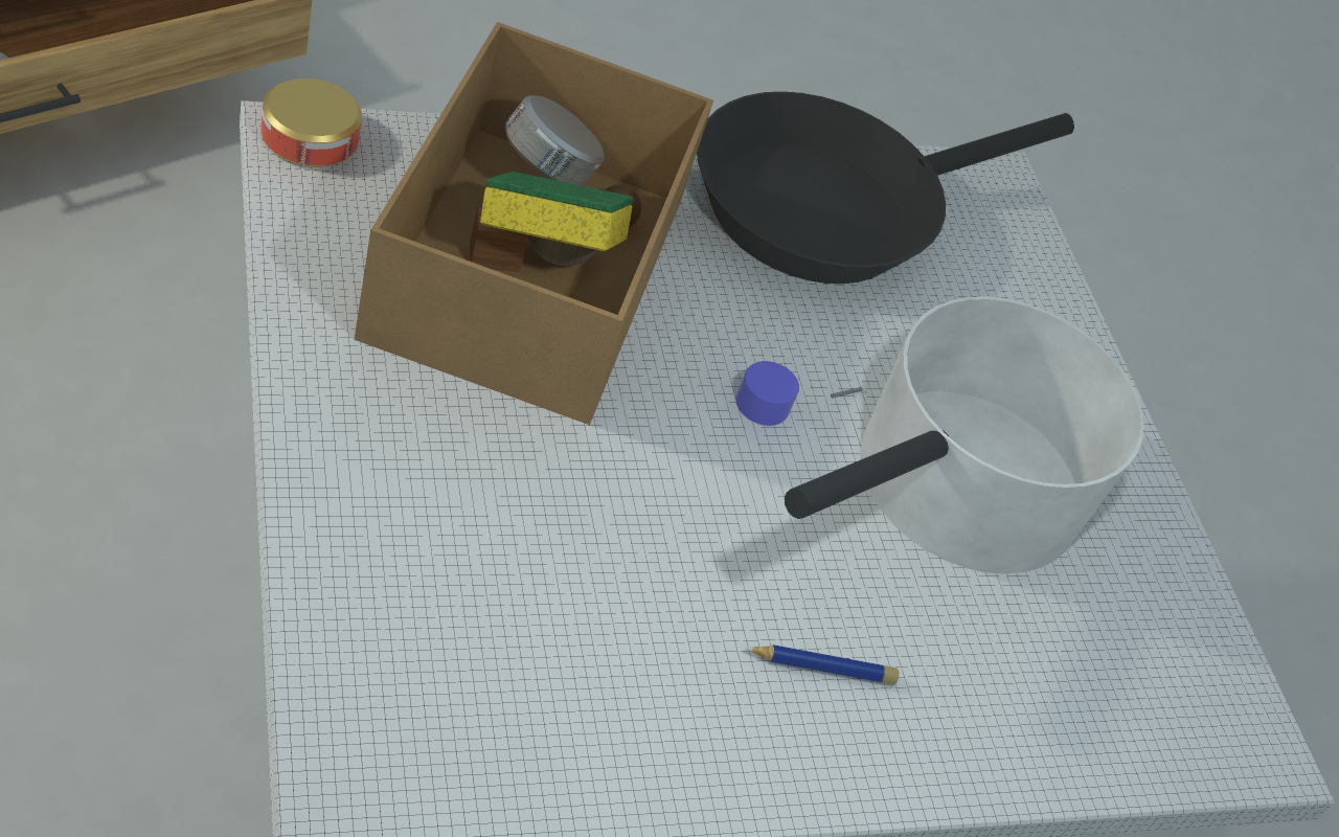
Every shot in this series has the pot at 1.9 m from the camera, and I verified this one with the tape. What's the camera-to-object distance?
1.9 m

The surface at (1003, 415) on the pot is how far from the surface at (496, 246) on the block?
roughly 0.59 m

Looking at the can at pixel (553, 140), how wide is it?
roughly 0.11 m

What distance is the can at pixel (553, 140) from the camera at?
roughly 1.82 m

